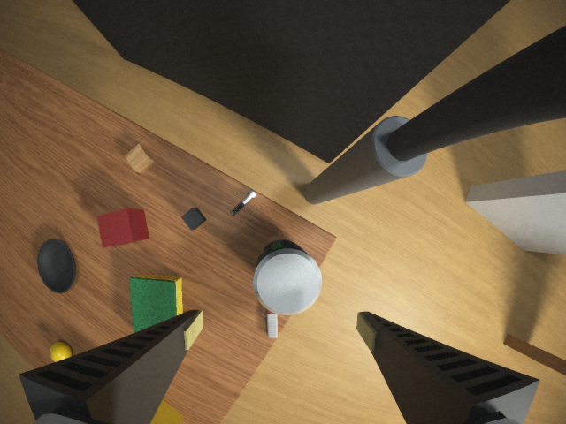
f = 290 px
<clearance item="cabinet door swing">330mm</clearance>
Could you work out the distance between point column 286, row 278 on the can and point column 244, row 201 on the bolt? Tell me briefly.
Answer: 145mm or so.
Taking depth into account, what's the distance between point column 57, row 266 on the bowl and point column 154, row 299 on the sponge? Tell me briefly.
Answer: Somewhere around 198mm.
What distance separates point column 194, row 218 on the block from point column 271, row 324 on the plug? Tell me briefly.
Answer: Roughly 175mm in a straight line.
